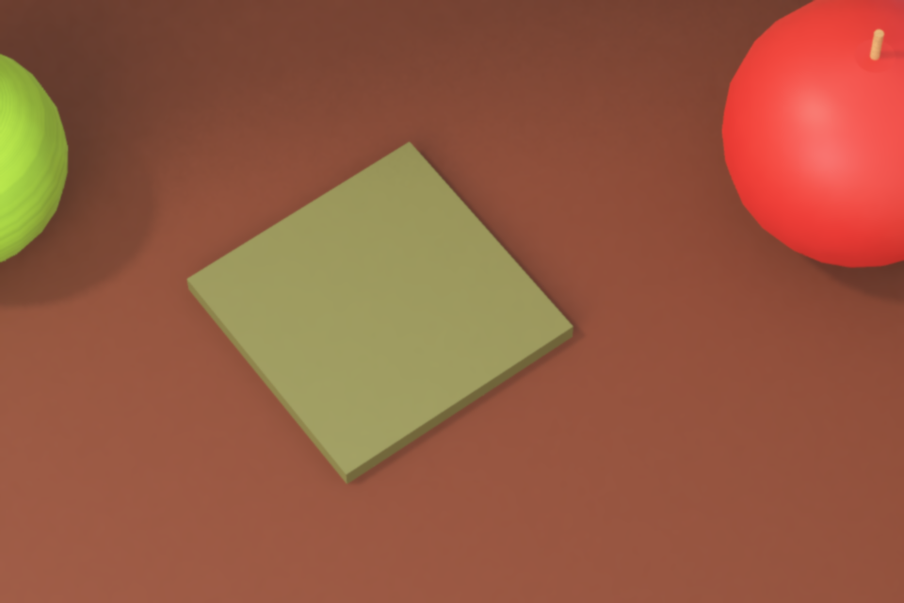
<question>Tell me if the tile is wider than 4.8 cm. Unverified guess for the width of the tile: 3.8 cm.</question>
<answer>Yes.</answer>
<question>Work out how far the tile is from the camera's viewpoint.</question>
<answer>82.7 cm.</answer>
